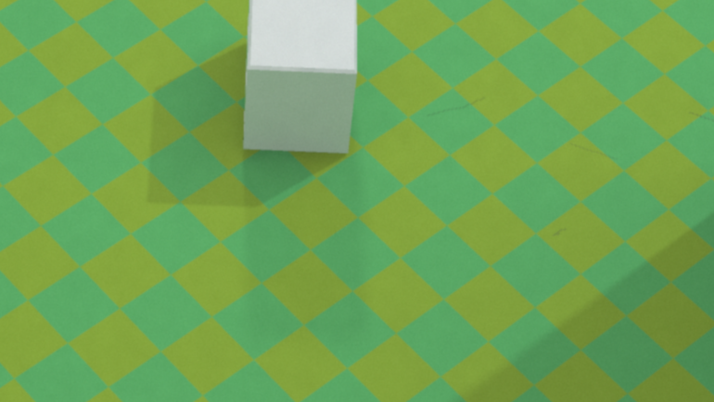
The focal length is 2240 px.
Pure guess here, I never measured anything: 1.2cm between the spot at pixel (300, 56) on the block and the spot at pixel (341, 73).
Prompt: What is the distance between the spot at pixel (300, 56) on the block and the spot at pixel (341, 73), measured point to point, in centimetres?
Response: 1.3cm

